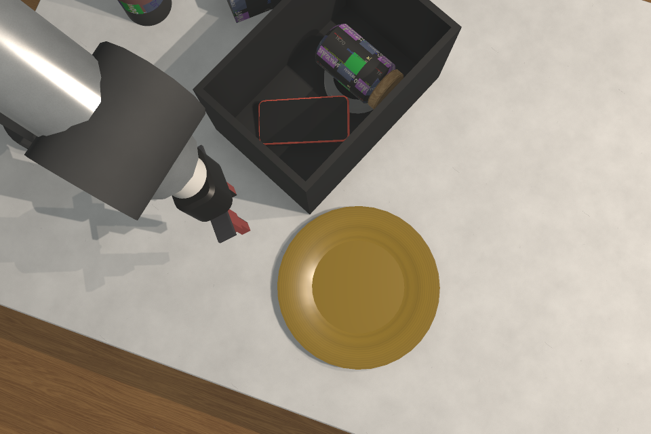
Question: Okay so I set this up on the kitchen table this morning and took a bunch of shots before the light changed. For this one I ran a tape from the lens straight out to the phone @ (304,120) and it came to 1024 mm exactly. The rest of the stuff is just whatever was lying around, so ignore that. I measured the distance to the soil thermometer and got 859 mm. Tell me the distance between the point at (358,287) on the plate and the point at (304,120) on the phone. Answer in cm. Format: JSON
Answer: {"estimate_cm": 29.3}

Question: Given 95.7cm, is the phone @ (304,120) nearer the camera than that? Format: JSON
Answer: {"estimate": false}

